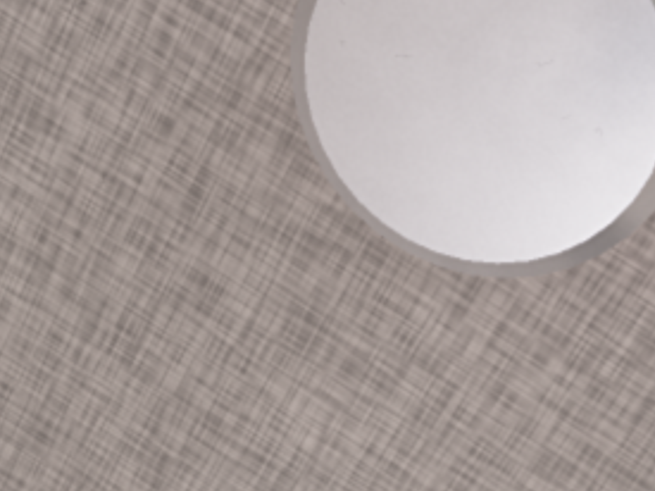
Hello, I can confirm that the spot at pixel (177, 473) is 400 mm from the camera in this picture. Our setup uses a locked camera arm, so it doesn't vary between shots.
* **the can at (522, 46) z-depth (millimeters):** 204
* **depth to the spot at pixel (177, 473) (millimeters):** 400
